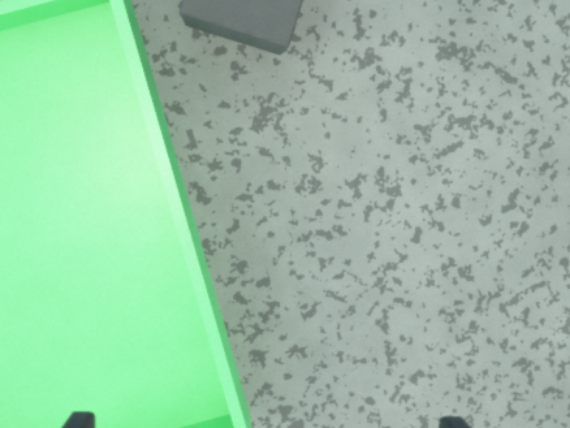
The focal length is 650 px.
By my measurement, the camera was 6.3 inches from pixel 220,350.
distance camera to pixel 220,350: 6.3 inches
